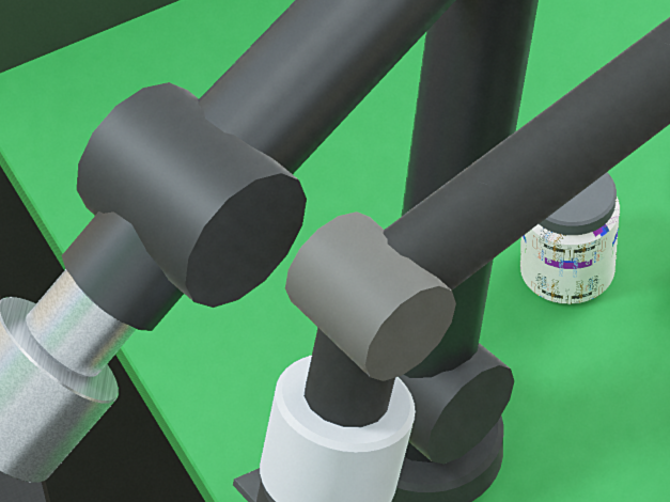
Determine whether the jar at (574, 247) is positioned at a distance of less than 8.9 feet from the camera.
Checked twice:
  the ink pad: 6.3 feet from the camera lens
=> yep
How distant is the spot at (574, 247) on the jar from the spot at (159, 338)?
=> 1.1 feet
